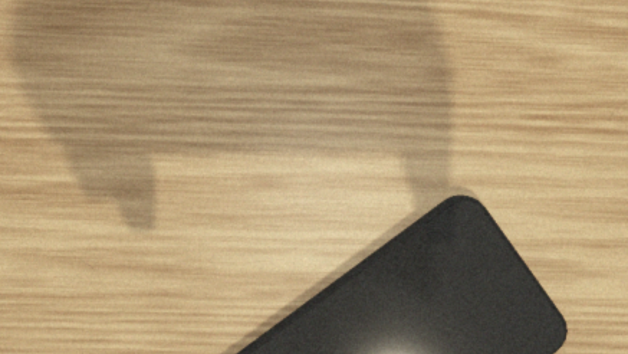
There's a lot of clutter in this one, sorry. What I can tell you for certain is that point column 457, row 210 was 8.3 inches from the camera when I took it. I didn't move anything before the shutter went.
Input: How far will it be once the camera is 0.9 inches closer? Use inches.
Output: 7.4 inches
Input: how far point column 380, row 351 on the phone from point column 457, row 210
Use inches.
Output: approx. 2.5 inches
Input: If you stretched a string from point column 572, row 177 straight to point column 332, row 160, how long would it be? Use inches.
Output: approx. 3.9 inches
